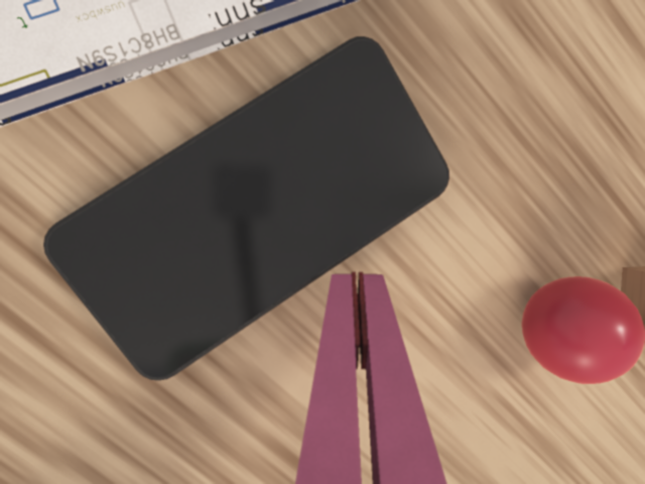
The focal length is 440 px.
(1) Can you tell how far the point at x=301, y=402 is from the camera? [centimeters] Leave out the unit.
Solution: 18.3
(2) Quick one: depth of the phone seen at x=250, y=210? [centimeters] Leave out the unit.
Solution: 16.2
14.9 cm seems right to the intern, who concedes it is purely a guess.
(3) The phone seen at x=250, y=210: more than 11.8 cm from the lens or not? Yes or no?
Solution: Yes
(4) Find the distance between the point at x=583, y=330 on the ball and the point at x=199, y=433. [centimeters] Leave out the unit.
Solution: 15.3
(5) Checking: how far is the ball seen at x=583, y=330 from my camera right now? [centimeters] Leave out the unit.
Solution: 15.9
